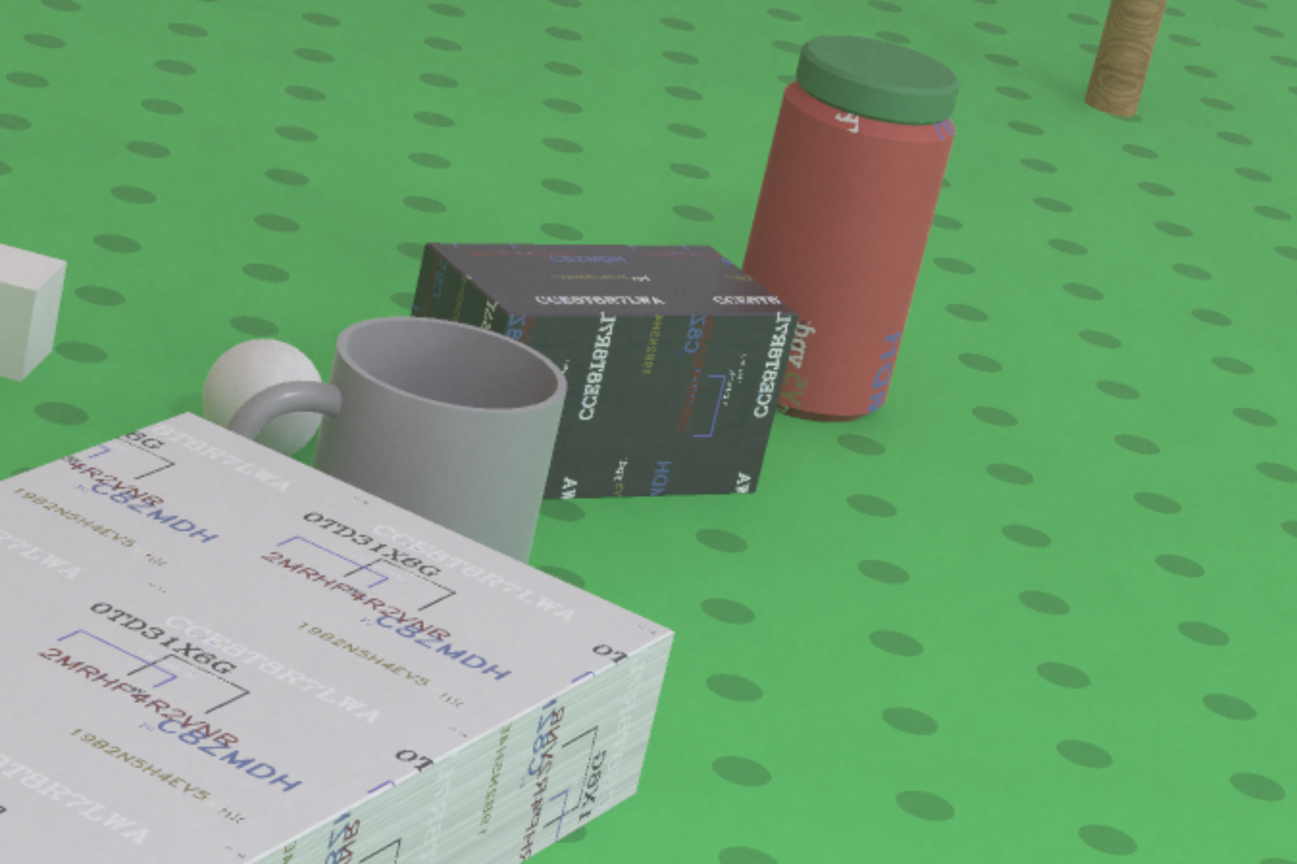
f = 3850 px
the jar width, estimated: 0.07 meters
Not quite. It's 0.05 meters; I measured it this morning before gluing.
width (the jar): 0.05 meters
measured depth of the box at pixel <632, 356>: 1.04 meters
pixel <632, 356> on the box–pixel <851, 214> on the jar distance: 0.11 meters
